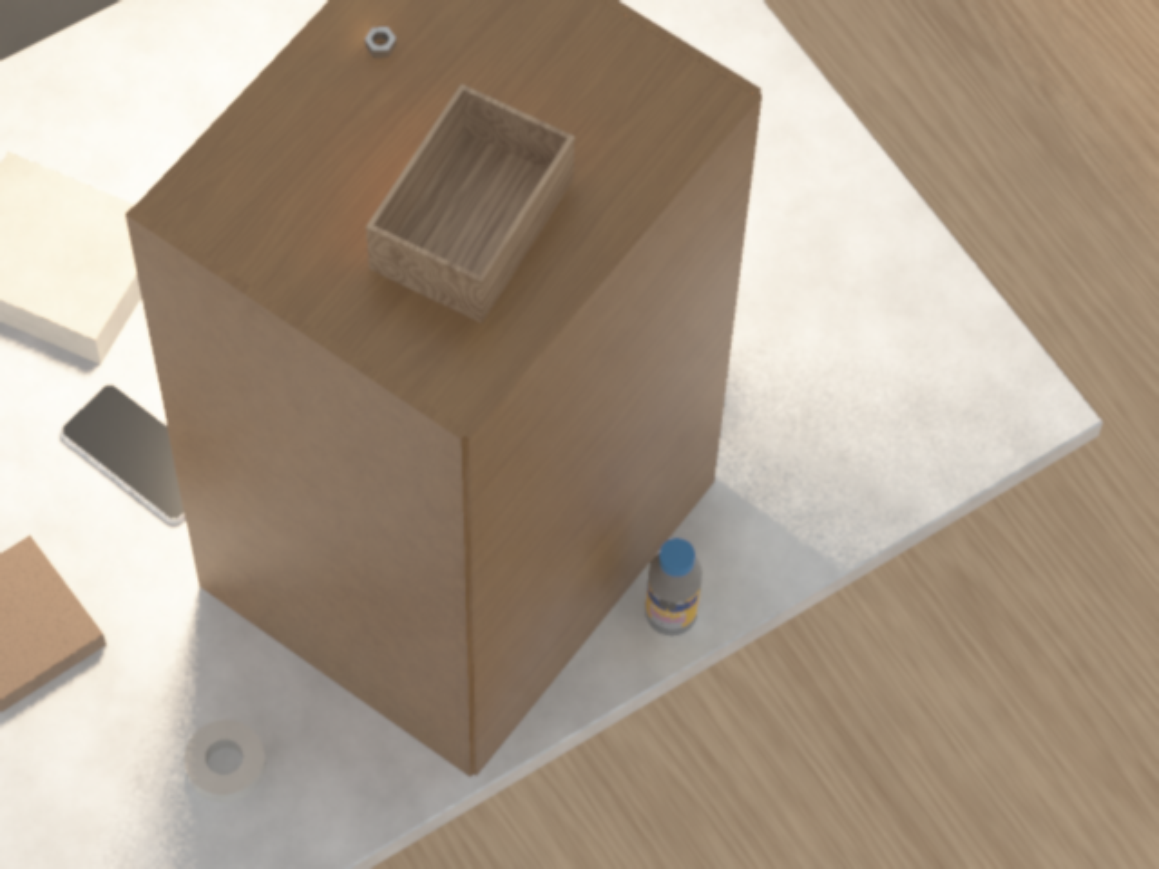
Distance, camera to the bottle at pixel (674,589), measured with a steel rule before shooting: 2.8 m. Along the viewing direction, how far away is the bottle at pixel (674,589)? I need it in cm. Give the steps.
Depth = 280.0 cm (from the question)
There's nothing to calculate: the depth is 280.0 cm.
